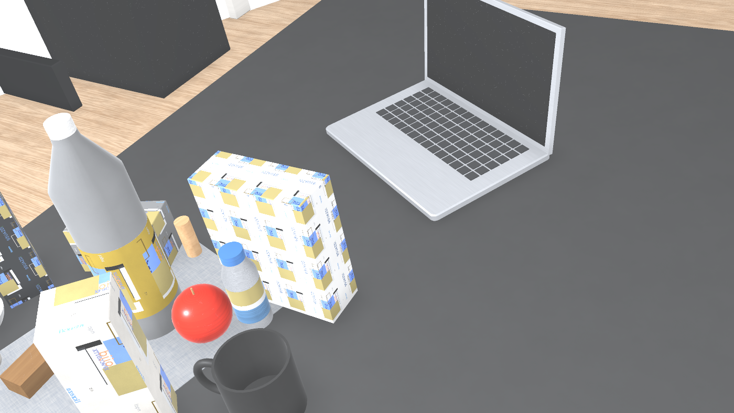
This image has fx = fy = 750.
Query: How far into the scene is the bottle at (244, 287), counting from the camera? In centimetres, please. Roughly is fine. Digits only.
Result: 90
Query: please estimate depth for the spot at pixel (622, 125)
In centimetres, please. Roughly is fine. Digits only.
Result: 115
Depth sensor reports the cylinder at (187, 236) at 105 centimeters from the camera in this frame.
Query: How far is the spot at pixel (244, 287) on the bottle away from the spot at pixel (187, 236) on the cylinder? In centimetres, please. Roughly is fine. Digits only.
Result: 20
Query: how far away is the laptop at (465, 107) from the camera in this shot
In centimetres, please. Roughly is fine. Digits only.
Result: 124
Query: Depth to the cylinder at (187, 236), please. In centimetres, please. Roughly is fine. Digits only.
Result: 105
